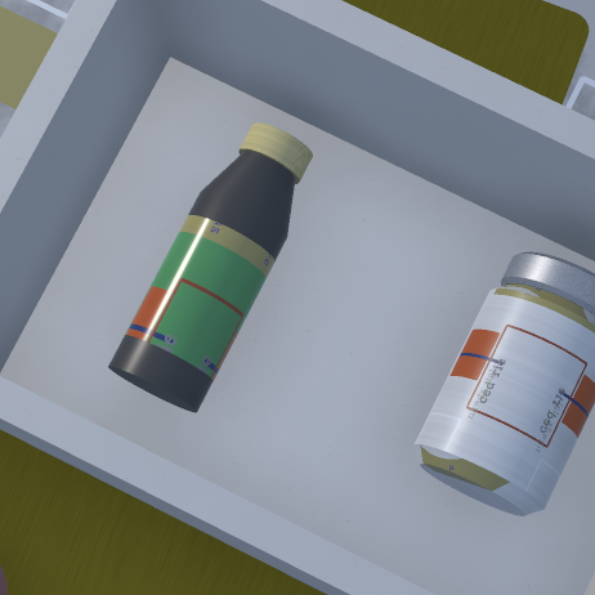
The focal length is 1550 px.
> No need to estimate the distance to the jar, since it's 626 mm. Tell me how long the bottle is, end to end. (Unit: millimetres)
127 mm.
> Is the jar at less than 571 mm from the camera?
Nope.
